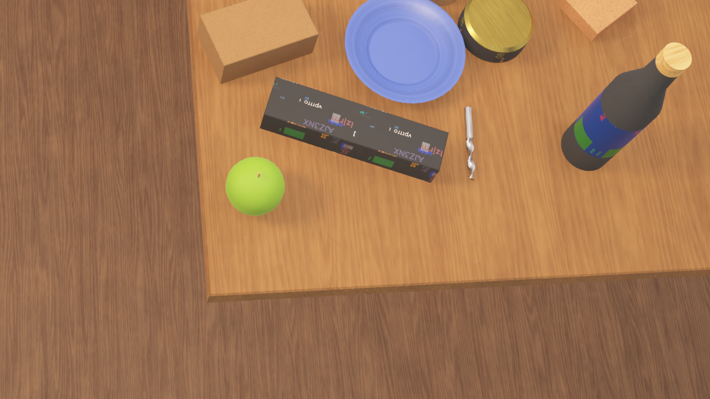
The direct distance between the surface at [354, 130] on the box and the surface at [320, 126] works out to 37 millimetres.
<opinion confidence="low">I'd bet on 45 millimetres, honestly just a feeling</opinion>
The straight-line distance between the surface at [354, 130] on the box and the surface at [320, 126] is 37 millimetres.
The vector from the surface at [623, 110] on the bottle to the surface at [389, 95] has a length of 259 millimetres.
